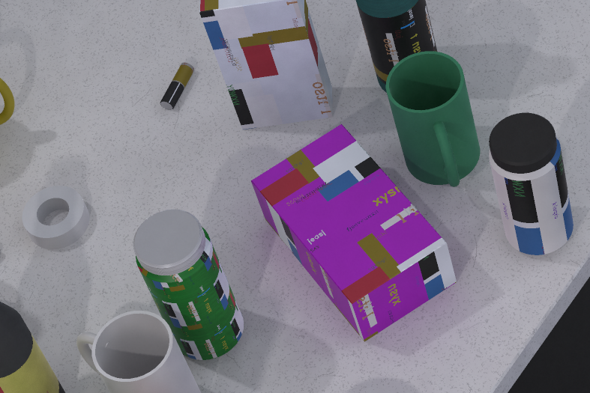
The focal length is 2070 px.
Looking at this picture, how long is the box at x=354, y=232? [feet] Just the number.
0.6
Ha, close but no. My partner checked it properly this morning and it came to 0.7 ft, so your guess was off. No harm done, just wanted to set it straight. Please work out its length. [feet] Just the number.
0.7
